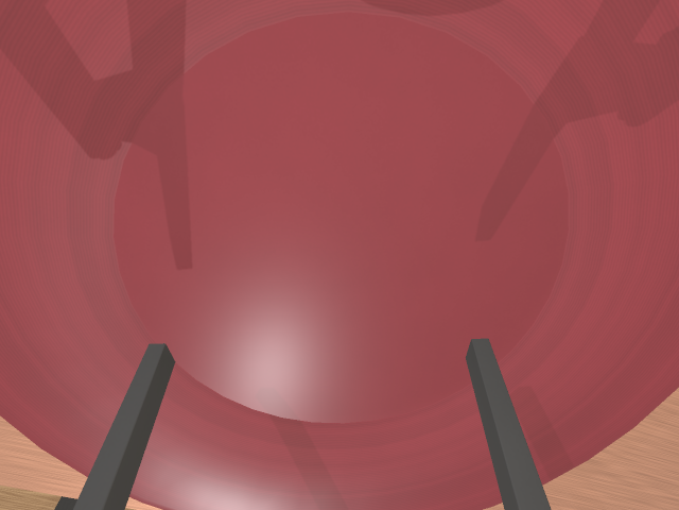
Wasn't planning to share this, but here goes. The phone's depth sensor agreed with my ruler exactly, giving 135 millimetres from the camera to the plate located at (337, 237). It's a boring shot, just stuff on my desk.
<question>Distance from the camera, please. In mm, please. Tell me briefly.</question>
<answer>Depth: 135 millimetres.</answer>
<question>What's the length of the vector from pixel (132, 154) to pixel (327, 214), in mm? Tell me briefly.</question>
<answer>It comes to 60 millimetres.</answer>
